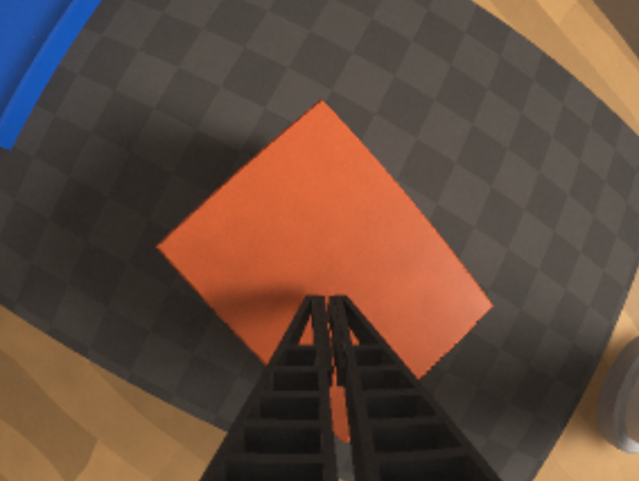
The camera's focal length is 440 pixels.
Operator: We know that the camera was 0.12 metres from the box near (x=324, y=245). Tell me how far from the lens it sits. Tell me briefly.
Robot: The camera is separated from the box near (x=324, y=245) by 0.12 metres.
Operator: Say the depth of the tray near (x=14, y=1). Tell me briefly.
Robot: In camera coordinates, the tray near (x=14, y=1) has a depth of 0.17 metres.
